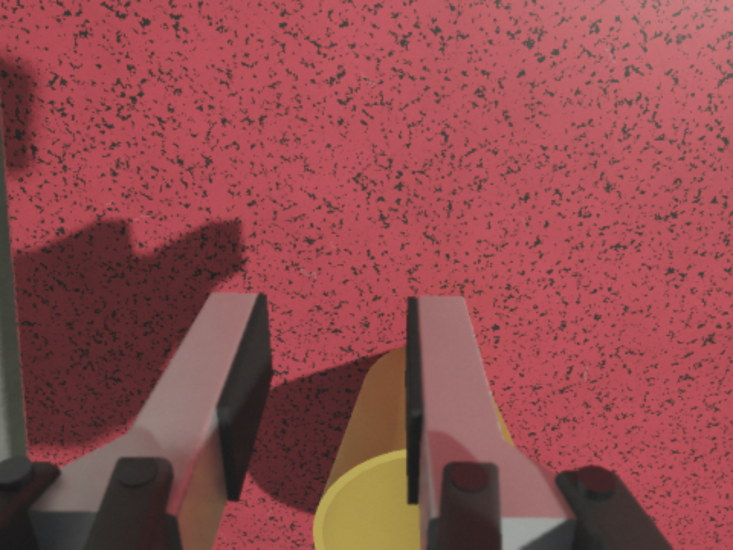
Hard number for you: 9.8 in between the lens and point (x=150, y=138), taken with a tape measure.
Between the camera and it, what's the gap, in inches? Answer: 9.8
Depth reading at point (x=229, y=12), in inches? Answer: 9
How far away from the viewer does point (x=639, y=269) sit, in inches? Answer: 10.3
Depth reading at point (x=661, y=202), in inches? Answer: 9.8
